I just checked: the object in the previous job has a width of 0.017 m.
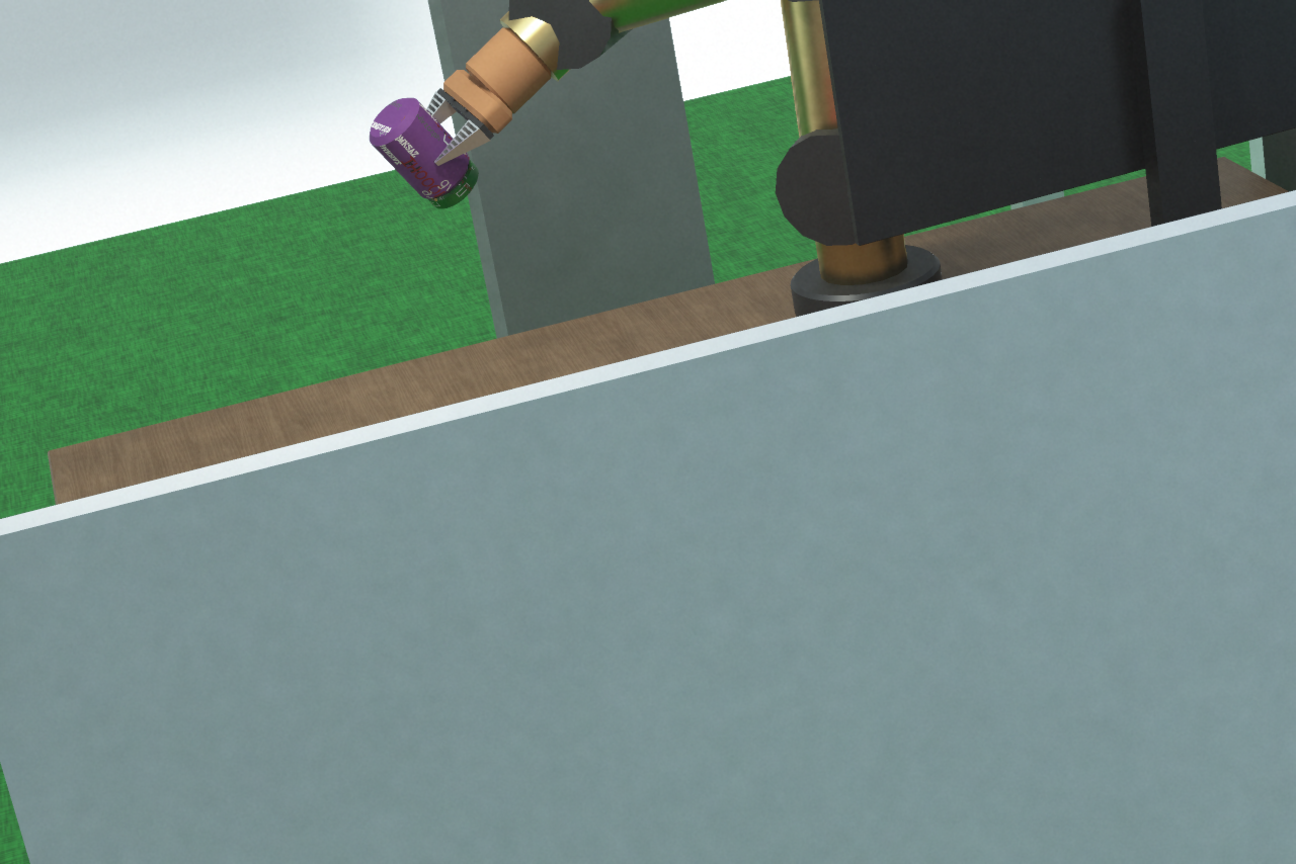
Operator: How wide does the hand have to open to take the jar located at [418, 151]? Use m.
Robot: 0.06 m
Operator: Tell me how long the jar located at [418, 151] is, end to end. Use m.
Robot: 0.11 m
